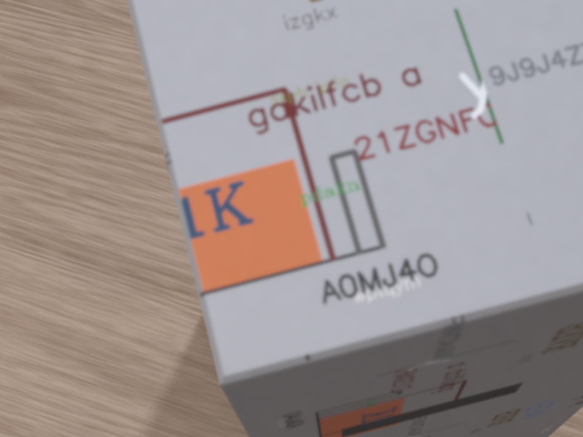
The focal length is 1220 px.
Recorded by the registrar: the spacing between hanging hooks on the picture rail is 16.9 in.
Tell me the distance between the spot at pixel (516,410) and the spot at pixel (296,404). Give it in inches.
3.4 in

